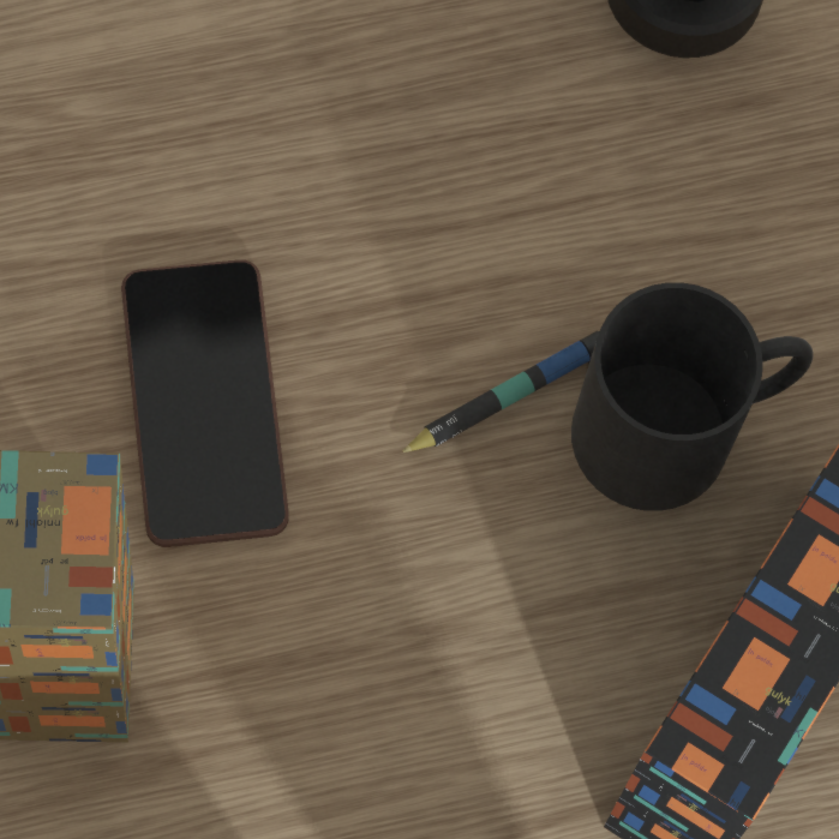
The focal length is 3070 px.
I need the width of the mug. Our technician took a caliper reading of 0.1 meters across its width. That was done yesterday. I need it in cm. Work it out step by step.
Physical span = 10.0 cm (your figure)
There's nothing to calculate: the width is 10.0 cm.
